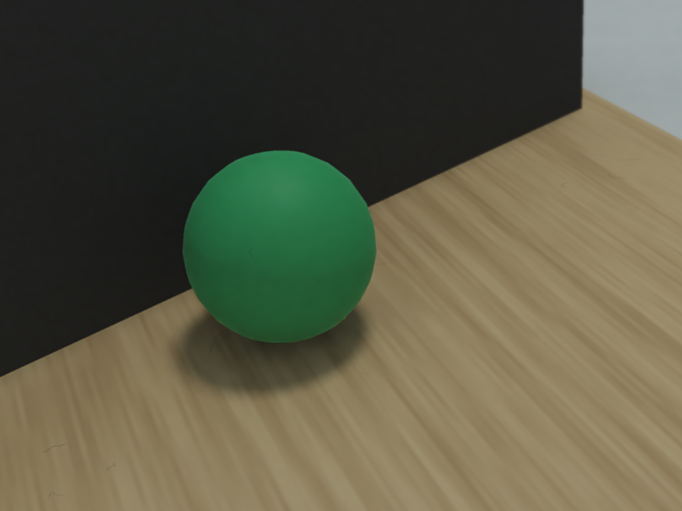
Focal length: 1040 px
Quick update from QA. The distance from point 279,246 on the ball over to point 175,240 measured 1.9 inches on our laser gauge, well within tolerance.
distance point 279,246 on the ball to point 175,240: 1.9 inches.
